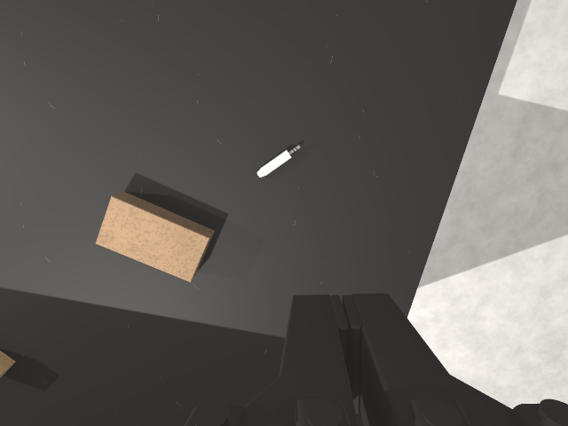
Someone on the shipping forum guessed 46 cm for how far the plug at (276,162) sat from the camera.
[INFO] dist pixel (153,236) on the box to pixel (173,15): 22 cm
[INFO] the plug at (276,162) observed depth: 32 cm
